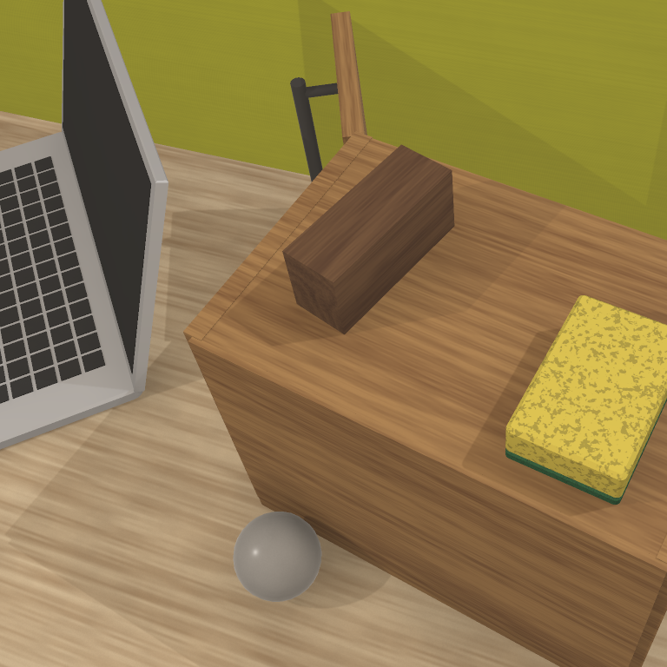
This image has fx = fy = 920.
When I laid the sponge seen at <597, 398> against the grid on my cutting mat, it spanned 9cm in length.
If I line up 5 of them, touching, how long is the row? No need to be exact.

45cm.

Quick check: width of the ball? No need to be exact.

5cm.

